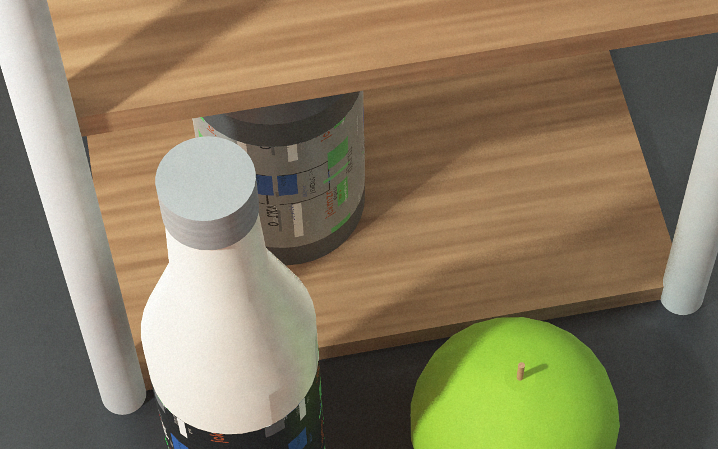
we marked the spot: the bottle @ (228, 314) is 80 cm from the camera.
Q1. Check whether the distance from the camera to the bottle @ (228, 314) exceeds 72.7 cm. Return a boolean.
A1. True

